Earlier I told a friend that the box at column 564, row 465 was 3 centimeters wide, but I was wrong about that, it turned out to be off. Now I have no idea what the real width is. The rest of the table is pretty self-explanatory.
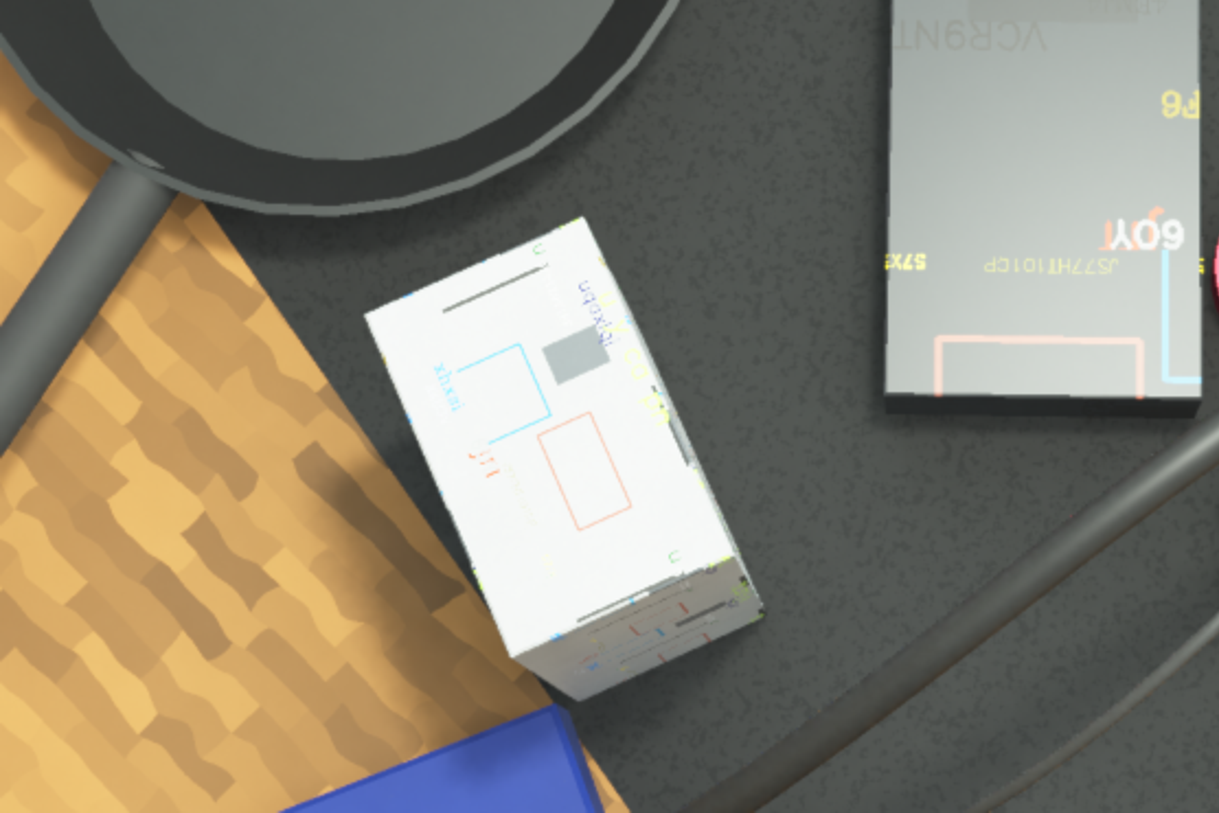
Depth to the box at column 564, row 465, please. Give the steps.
Physical size ≈ 6.3 cm
Endpoints: (453, 516), (677, 416)
Apparent size = √((677 − 453)² + (516 − 416)²) = 245 px
Focal length ≈ 3280 px
Distance from the camera = focal length × physical size ÷ apparent size = 3280 × 6.3 ÷ 245 = 84.3 cm
